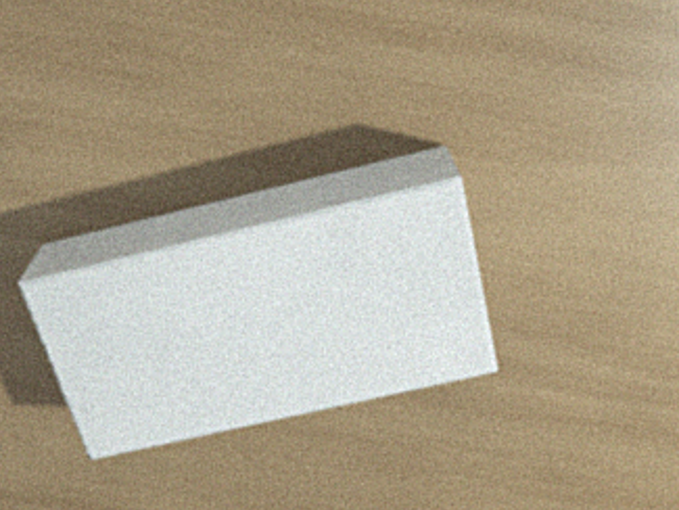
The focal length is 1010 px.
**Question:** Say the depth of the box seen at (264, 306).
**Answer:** 22 centimeters

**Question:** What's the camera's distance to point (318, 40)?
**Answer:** 22.5 centimeters

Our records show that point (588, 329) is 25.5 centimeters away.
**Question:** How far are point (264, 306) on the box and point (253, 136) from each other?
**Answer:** 4 centimeters

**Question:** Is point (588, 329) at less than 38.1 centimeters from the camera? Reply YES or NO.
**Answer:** YES

